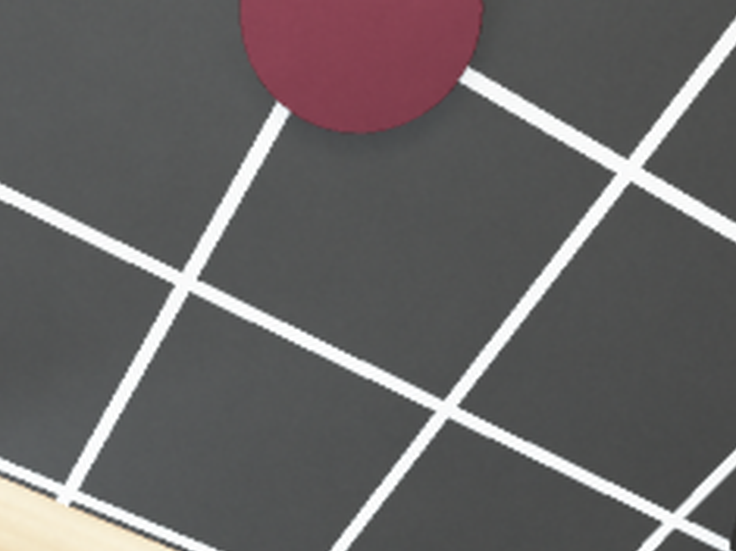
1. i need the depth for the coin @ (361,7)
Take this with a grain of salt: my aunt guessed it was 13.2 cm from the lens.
I'd say 10.2 cm.
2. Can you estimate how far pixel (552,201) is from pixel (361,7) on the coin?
About 3.2 cm, straight-line.
